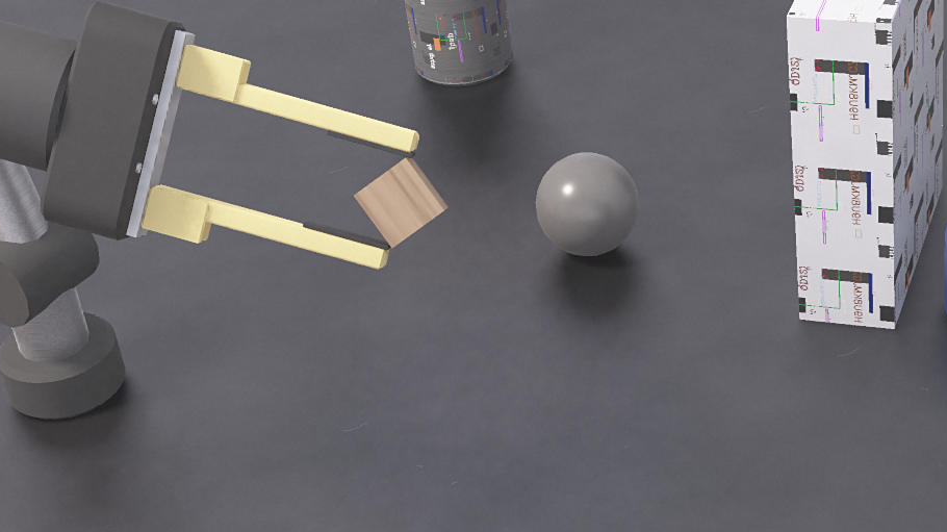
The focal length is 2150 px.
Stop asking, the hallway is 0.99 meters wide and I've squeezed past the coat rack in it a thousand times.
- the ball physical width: 0.07 meters.
